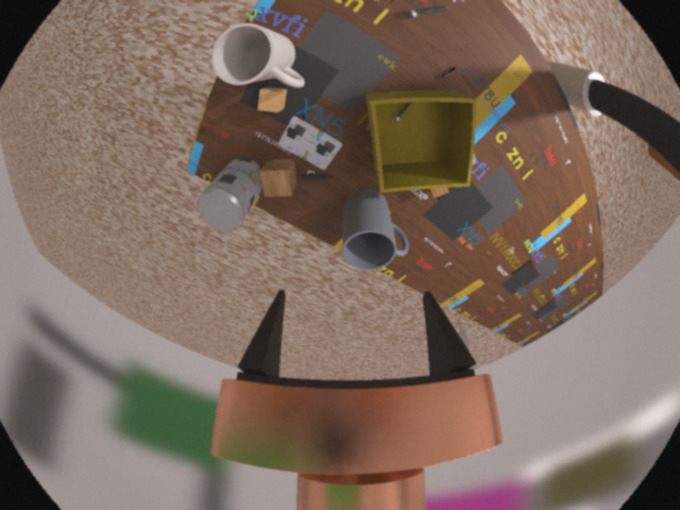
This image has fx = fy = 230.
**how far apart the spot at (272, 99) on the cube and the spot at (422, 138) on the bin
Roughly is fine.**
22 cm.

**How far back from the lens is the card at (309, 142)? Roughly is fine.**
33 cm.

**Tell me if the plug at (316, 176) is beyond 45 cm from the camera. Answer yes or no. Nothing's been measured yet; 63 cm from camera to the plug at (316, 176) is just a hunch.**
No.

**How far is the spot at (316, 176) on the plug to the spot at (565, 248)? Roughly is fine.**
68 cm.

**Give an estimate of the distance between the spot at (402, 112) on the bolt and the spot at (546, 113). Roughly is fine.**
27 cm.

